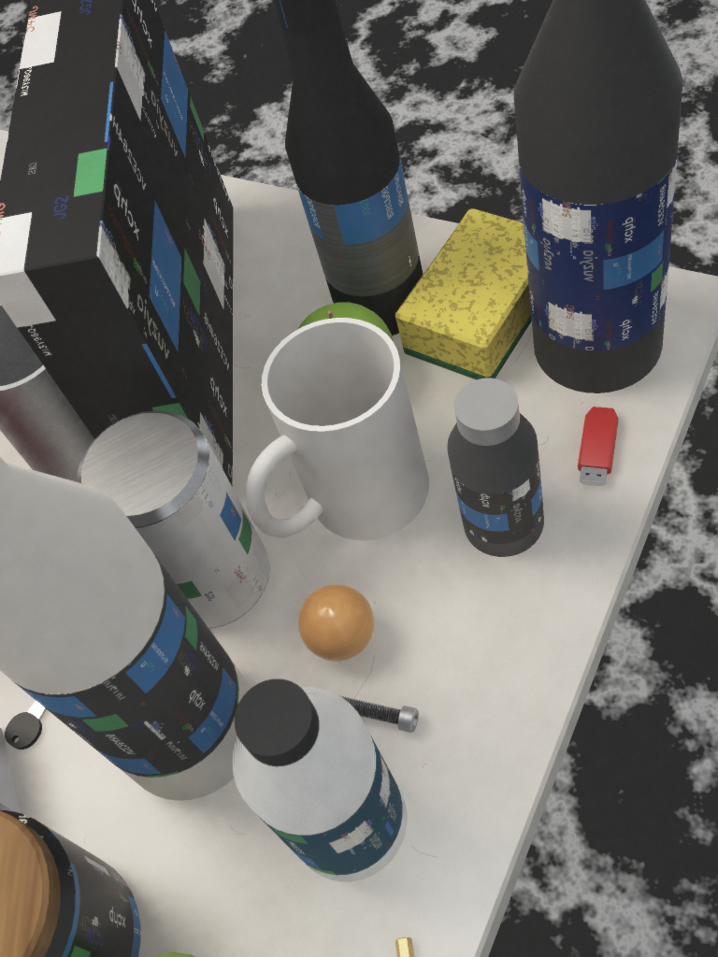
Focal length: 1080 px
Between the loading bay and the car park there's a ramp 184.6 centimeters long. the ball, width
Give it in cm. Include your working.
Depth: about 55.4 cm
Opposite edges: (298, 622), (374, 622)
Apparent size = 374 - 298 = 76 px
True size = depth * apparent size / focal length = 55.4 * 76 / 1080 = 3.9 cm
